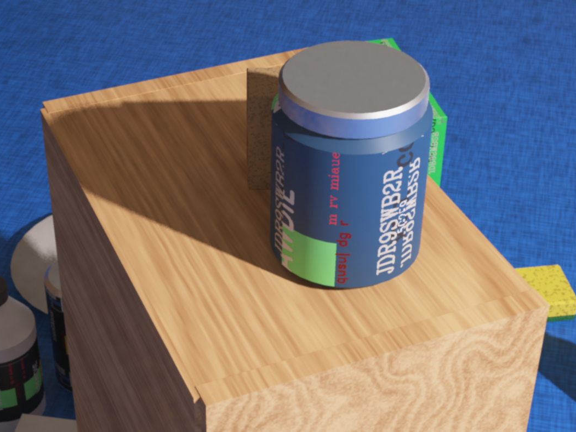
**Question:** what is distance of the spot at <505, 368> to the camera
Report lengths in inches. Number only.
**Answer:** 26.7

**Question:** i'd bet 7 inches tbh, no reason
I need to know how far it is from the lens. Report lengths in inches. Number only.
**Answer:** 26.7

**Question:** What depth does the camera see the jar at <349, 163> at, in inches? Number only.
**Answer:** 24.2

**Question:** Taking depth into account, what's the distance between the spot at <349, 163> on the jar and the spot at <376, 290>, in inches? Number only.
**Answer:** 3.4

